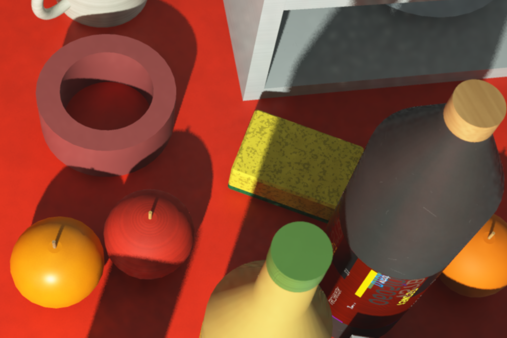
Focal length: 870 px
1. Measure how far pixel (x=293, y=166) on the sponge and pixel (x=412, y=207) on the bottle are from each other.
24.7 cm
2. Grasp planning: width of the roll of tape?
11 cm
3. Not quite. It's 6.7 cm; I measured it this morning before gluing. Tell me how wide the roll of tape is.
6.7 cm
